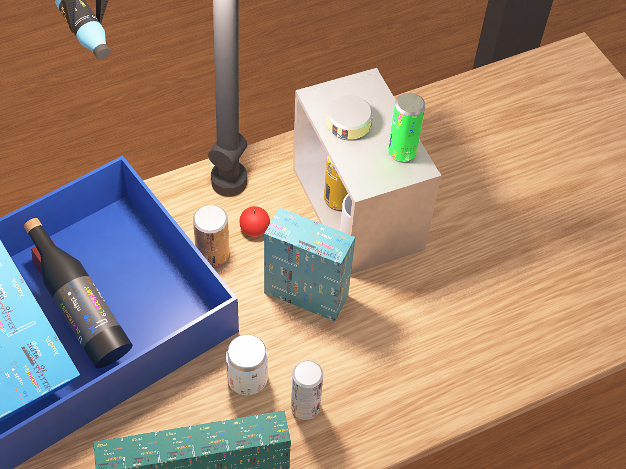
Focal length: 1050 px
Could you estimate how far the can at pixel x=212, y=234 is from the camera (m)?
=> 1.97
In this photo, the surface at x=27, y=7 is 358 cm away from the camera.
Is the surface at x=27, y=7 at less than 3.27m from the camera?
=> nope
